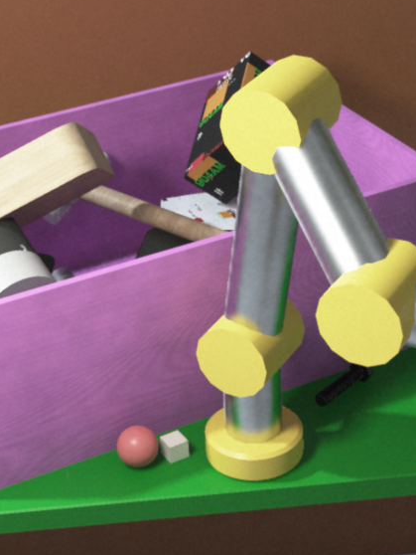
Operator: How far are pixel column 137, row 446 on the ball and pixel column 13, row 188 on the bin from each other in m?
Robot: around 0.3 m
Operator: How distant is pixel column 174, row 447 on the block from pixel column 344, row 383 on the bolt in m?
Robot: around 0.22 m
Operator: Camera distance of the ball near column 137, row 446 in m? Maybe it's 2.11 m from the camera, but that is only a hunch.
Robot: around 1.43 m
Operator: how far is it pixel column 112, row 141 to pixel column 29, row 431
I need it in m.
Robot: around 0.49 m
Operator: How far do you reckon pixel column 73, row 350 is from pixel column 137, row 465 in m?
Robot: around 0.15 m
